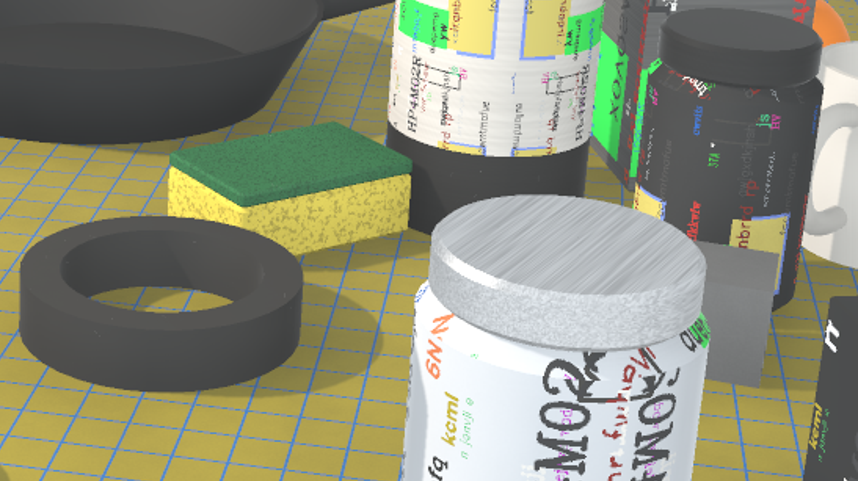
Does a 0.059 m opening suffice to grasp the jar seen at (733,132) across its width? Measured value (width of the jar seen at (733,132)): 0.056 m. Yep.
